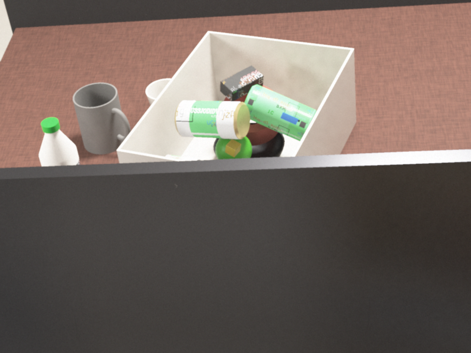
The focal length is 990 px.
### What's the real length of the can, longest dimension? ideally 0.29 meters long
0.13 meters.

